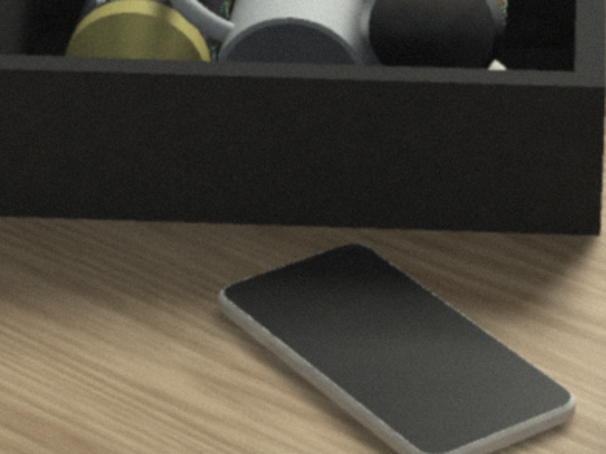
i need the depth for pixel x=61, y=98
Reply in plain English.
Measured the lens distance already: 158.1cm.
That's 158.1cm.
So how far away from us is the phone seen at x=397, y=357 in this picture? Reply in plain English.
146.2cm.
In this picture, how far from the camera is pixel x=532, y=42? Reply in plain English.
180cm.
